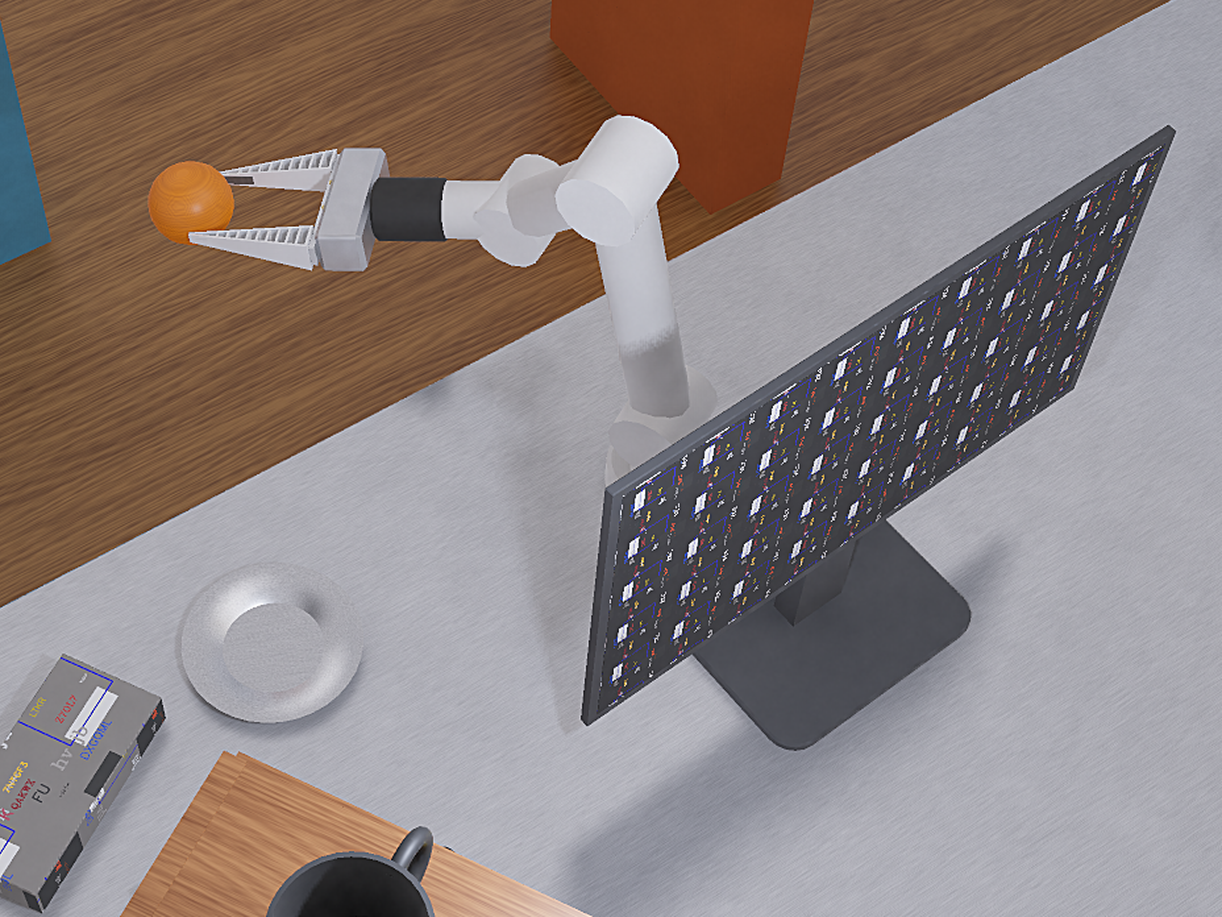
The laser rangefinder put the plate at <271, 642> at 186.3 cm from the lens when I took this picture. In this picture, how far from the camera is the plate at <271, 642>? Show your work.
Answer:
Depth: about 186.3 cm (as stated)
Answer: 186.3 cm
